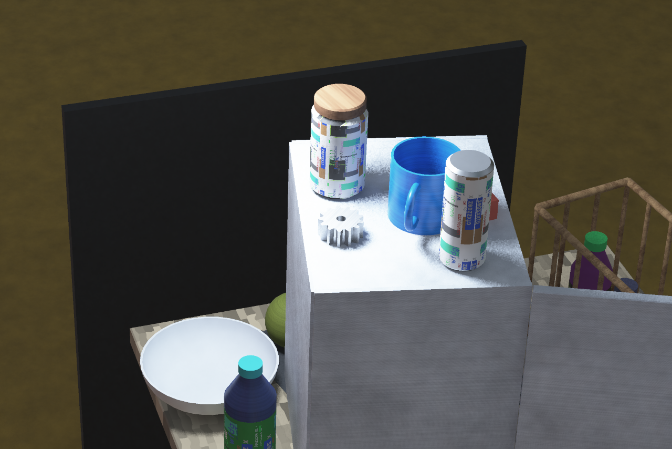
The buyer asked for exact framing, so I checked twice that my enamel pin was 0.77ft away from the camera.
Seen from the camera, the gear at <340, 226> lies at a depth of 7.1ft.
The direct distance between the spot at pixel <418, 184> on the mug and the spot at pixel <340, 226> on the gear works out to 0.3ft.
